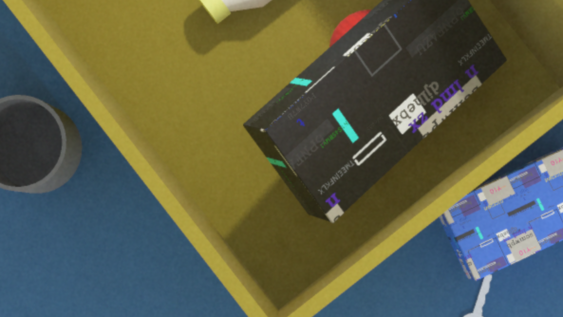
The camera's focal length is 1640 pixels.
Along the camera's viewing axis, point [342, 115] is 46.2 in out.
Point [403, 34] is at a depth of 46.8 in.
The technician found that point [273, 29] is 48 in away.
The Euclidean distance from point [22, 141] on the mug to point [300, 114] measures 9.4 in.
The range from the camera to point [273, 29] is 48 in.
